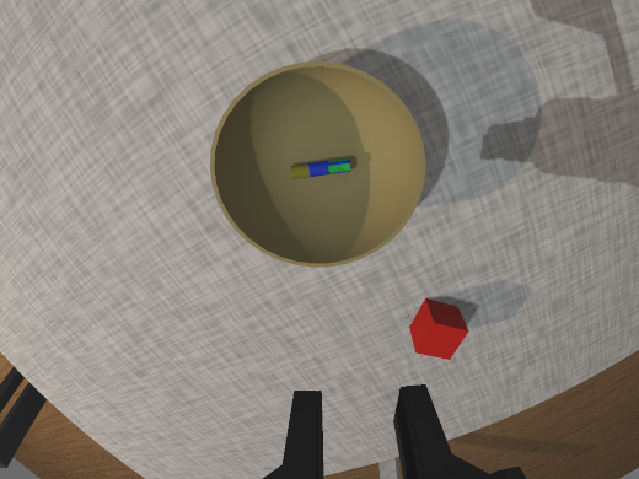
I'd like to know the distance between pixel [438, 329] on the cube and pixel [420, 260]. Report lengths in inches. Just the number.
2.4
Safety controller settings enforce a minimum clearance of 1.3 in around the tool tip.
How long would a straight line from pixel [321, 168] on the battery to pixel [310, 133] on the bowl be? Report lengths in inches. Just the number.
1.1
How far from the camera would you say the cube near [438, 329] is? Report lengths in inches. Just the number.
12.1
